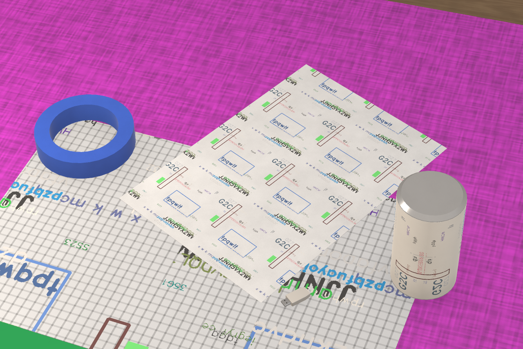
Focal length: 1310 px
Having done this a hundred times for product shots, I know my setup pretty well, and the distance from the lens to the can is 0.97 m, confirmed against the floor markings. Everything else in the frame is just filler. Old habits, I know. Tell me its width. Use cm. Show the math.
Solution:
Distance from the camera ≈ 97.0 cm, as given
Endpoints: (393, 232), (461, 238)
Apparent size = √((461 - 393)² + (238 - 232)²) = 68 px
Physical size = distance from the camera · apparent size / focal length = 97.0 · 68 / 1310 = 5.0 cm
